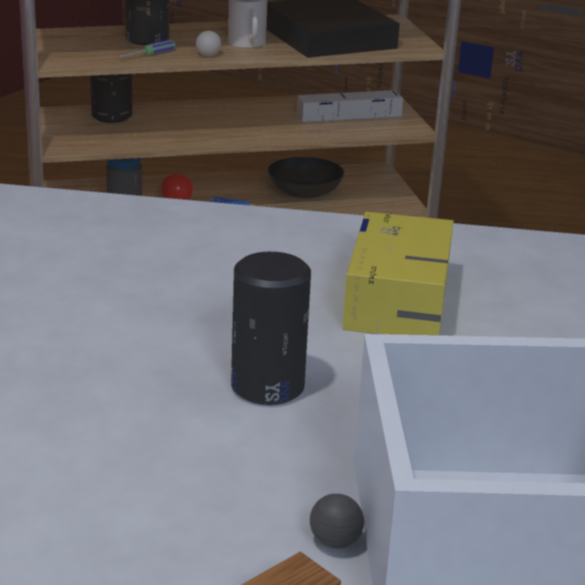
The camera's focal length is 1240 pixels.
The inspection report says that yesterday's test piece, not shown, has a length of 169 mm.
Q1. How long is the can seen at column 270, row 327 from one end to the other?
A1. 134 mm

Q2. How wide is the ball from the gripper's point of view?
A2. 38 mm

